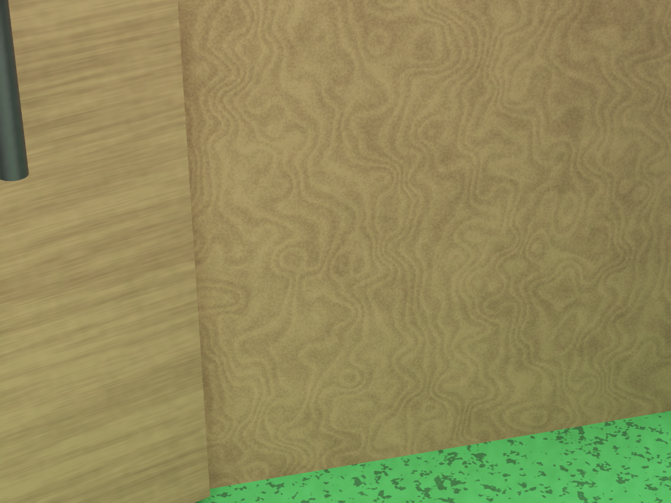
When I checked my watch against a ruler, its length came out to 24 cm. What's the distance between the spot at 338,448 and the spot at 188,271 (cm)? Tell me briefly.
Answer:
About 12.9 cm, straight-line.
